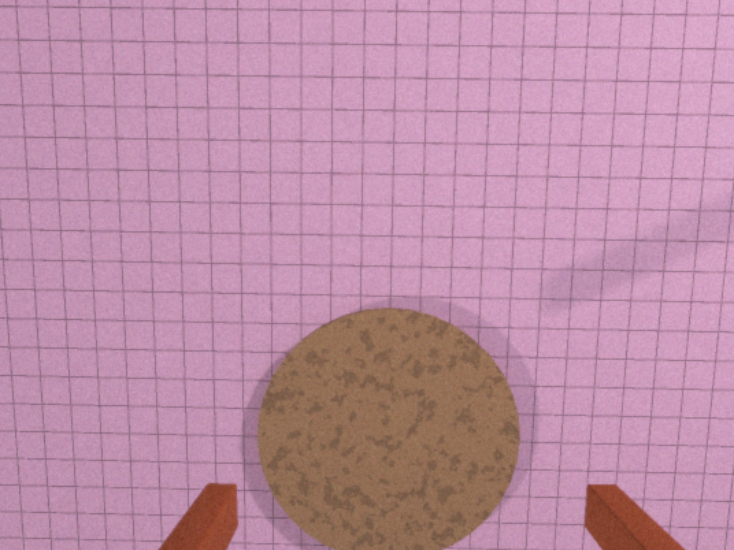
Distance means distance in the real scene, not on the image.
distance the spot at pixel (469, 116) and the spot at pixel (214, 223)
9 cm
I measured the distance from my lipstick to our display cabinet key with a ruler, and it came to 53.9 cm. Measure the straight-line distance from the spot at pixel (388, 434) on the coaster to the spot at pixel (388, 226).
7 cm
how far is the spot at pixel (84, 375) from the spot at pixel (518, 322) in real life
15 cm
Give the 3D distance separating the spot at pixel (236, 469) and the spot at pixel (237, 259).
7.4 cm
